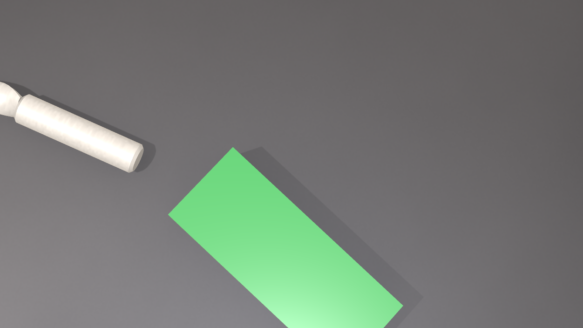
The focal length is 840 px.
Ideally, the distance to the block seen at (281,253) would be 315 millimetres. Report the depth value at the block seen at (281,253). It's 233 millimetres away.
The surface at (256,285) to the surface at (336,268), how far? Roughly 23 millimetres in a straight line.
